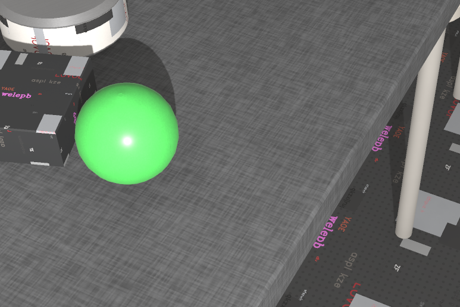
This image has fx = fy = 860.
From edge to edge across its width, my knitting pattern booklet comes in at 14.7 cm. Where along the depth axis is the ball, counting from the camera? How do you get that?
Actual size ≈ 5.5 cm
Edges: (75, 133), (178, 133)
Size in pixels = 178 - 75 = 103 px
Depth = focal length * actual size / size in pixels = 860 * 5.5 / 103 = 45.9 cm
